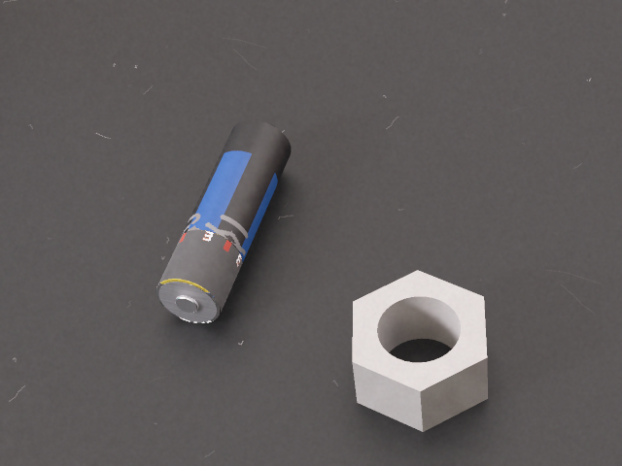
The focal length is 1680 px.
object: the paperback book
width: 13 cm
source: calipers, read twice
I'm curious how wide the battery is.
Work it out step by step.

Distance from the camera ≈ 52.6 cm
Edges: (196, 207), (253, 235)
Apparent span = √((253 − 196)² + (235 − 207)²) = 64 px
Real span = distance from the camera × apparent span ÷ focal length = 52.6 × 64 ÷ 1680 = 2.0 cm
